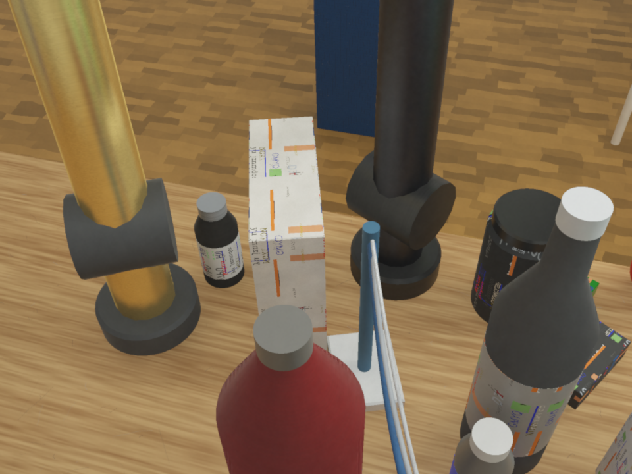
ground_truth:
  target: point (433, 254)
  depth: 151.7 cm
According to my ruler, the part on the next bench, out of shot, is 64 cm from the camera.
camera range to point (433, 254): 151.7 cm
